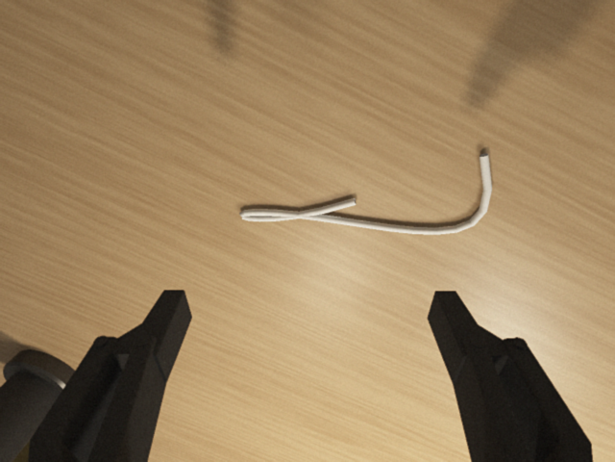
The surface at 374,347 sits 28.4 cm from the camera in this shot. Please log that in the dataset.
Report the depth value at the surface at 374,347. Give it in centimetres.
The range from the camera to the surface at 374,347 is 28.4 cm.
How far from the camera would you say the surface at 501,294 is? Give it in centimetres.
The surface at 501,294 sits 23.3 cm from the camera.
